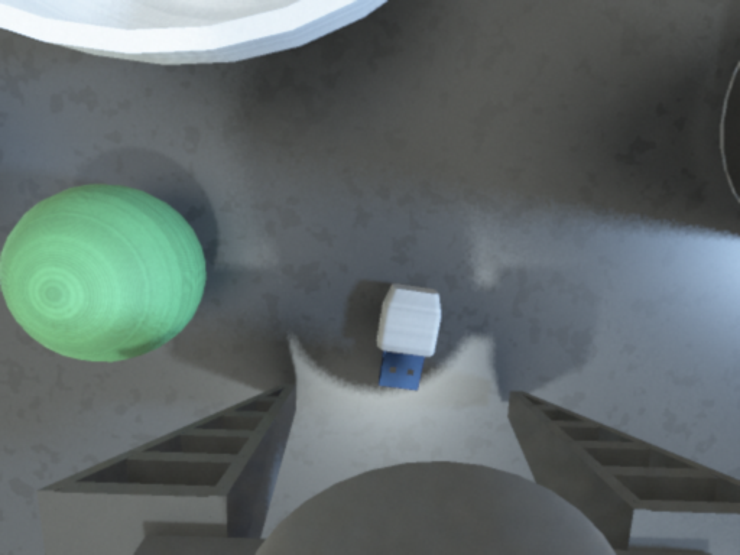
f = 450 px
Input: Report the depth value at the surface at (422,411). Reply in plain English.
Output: Approximately 14.2 cm.
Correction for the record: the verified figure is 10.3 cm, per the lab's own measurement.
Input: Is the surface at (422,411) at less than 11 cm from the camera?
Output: Yes
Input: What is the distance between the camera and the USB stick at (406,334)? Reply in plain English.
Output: It's 9.3 cm away.
